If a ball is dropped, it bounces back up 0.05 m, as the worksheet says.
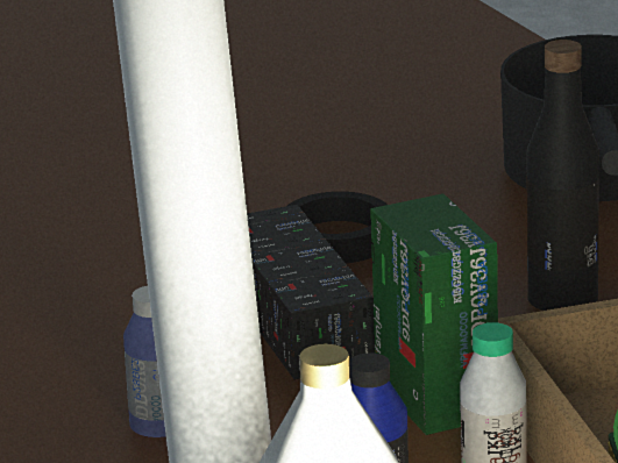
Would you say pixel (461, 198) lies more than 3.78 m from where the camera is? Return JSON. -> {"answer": false}
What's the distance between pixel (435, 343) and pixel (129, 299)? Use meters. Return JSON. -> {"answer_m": 0.37}
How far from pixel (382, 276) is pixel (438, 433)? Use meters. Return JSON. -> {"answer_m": 0.13}
